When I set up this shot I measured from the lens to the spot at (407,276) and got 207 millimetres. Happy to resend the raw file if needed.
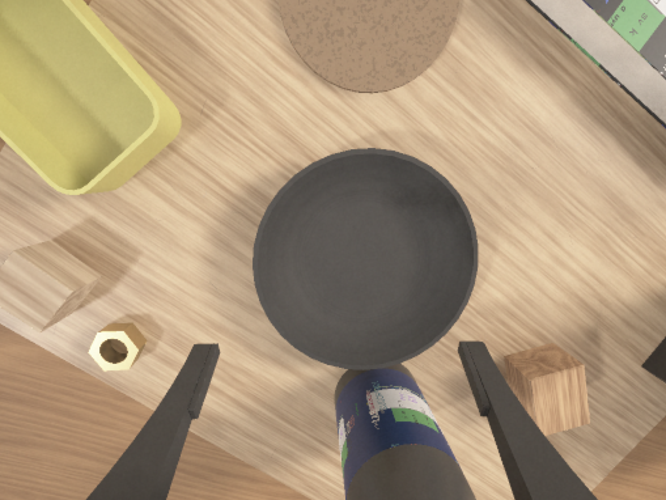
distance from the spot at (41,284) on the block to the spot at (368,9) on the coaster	193 millimetres
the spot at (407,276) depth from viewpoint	207 millimetres
